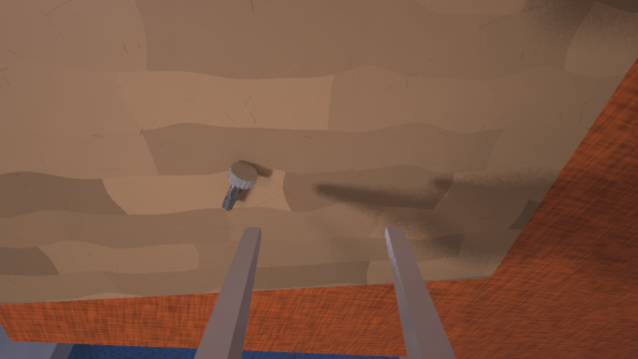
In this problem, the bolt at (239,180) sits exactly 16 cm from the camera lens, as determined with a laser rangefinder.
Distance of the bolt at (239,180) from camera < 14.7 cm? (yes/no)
no
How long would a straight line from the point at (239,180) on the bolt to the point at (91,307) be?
~18.7 cm
